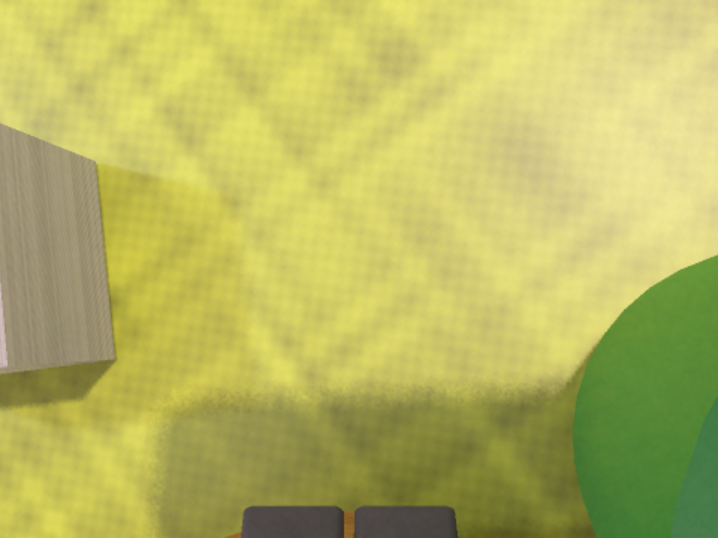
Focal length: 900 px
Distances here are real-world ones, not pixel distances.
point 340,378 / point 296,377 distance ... 6 millimetres.
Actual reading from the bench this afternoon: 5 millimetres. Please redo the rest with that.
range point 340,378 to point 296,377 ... 5 millimetres.
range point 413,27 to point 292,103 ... 16 millimetres.
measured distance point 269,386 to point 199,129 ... 31 millimetres.
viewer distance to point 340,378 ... 101 millimetres.
